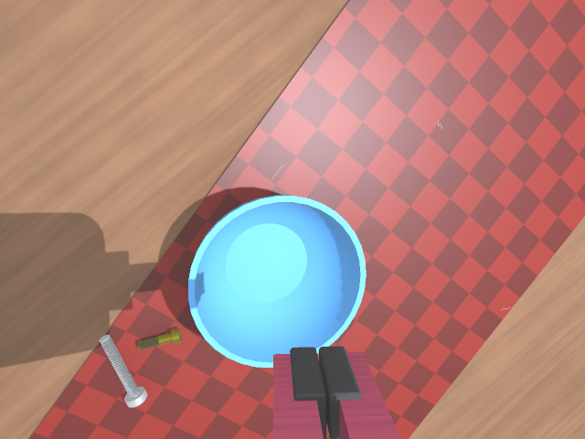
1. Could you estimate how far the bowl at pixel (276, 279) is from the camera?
24.8 centimetres.
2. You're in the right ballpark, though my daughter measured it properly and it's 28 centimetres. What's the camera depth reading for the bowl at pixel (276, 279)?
28 centimetres.
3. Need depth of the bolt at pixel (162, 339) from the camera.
26.7 centimetres.
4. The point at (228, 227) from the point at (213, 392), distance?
11.8 centimetres.
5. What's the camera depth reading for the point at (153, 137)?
24.6 centimetres.
